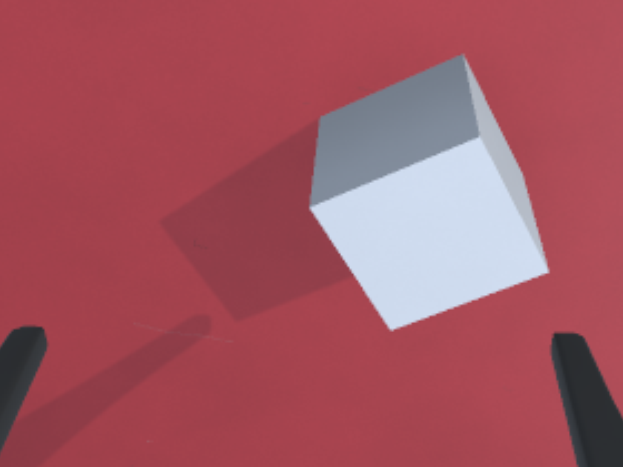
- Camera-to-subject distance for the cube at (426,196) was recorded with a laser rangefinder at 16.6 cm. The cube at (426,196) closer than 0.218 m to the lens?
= yes
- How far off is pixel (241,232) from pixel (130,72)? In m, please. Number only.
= 0.05
